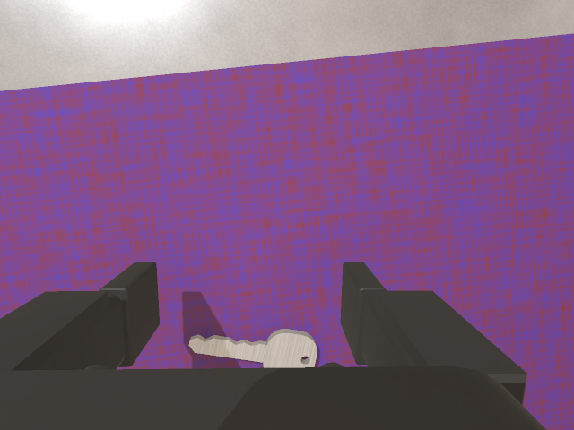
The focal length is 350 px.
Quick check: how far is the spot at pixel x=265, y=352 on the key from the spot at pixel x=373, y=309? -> About 2.9 inches
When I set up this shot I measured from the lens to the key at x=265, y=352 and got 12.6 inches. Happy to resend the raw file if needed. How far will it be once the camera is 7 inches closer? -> 5.6 inches
